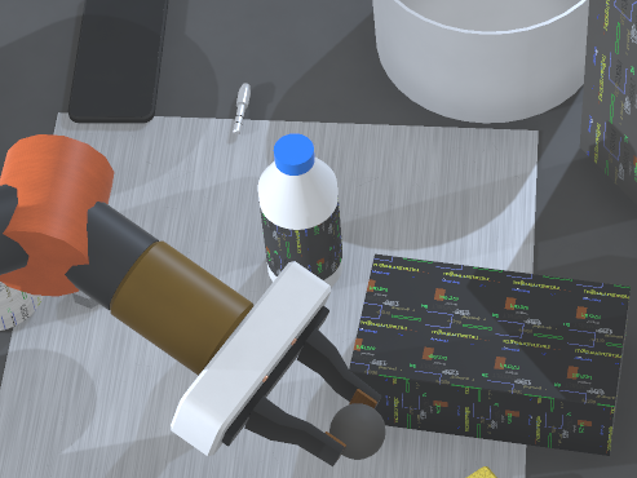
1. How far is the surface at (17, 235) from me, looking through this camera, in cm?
I'd say 142 centimetres.
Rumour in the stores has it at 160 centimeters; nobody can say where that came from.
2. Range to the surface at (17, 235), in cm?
Somewhere near 142 centimetres.
